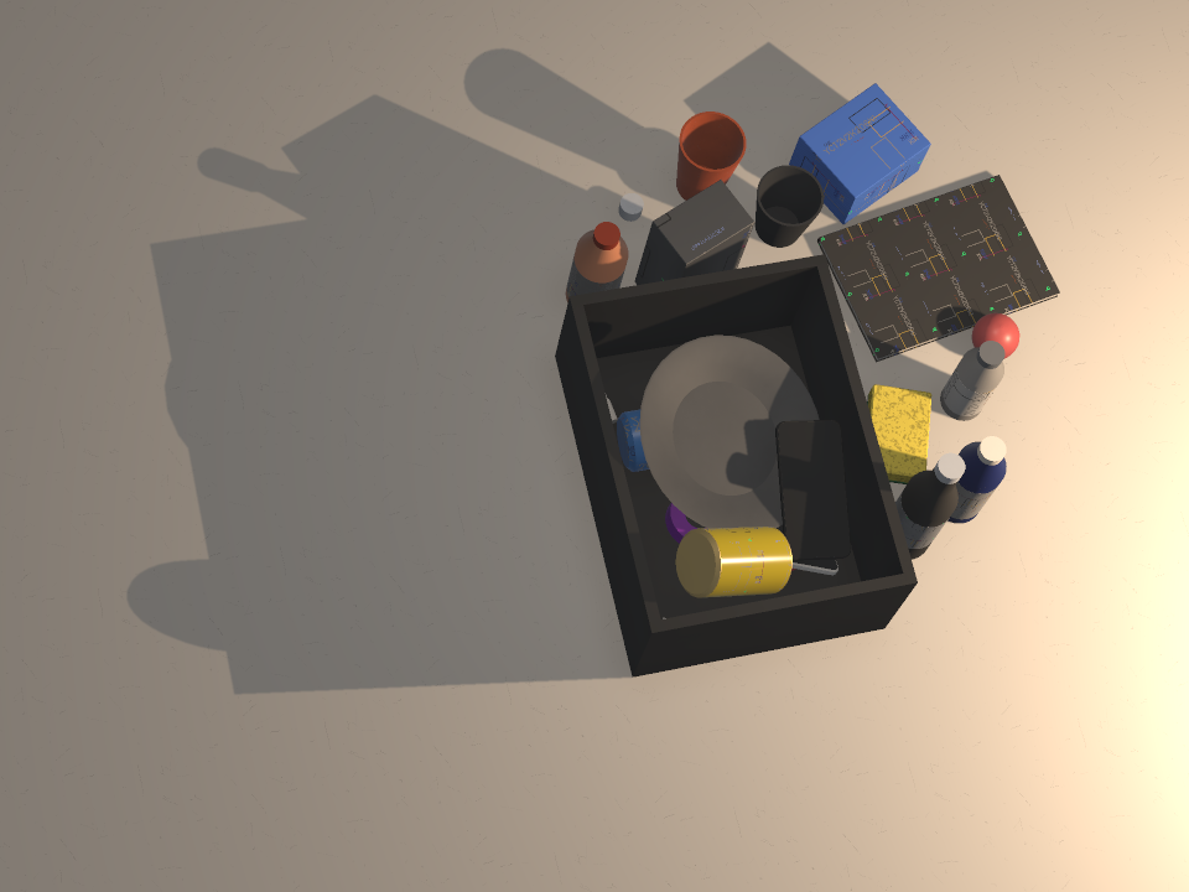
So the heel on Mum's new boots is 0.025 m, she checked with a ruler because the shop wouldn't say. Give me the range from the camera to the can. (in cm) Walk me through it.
True size ≈ 7.2 cm
Endpoints: (732, 528), (736, 595)
Apparent size = √((736 - 732)² + (595 - 528)²) = 67 px
Focal length ≈ 2620 px
Distance = focal length · true size / apparent size = 2620 · 7.2 / 67 = 281.6 cm
